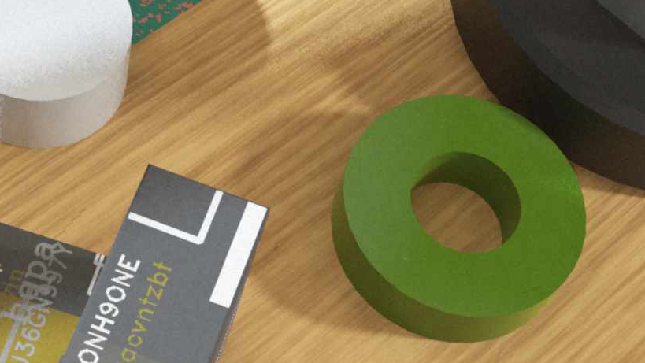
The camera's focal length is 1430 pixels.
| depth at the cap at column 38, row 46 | 39.4 cm |
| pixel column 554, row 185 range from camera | 41.2 cm |
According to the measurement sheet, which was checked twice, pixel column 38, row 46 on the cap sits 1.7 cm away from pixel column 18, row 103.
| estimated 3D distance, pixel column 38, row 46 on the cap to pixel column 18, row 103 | 1.7 cm |
